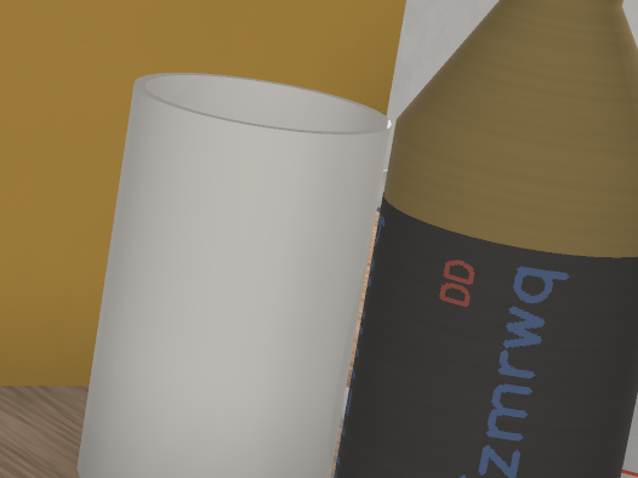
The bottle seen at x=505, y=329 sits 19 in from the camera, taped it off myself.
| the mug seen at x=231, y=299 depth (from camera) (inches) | 21.6 |
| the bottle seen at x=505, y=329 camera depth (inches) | 19 |
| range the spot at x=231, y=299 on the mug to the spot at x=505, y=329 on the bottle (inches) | 3.3 |
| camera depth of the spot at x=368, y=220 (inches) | 22.2 |
